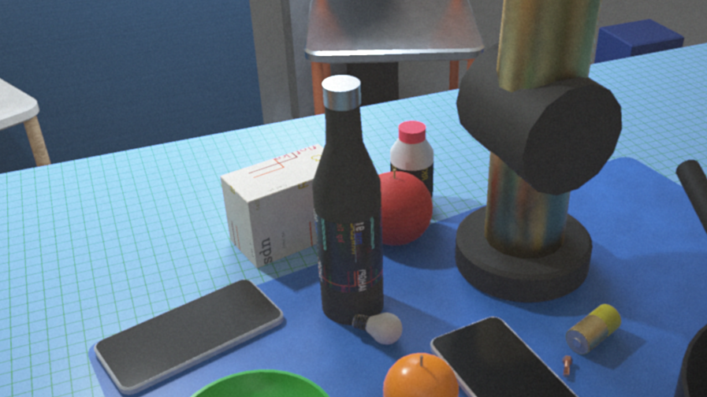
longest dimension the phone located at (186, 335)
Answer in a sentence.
The span of the phone located at (186, 335) along its longest direction is 15.8 cm.
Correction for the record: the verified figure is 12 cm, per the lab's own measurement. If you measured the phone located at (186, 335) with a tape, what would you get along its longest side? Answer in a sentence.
The true length of the phone located at (186, 335), not its pixel size, is 12 cm.
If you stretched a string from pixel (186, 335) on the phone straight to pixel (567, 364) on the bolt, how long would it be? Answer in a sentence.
The Euclidean distance from pixel (186, 335) on the phone to pixel (567, 364) on the bolt measures 26 cm.
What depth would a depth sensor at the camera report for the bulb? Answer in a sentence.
Along the camera's viewing axis, the bulb is 53.5 cm out.
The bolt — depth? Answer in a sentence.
The camera sees the bolt at a depth of 52.5 cm.
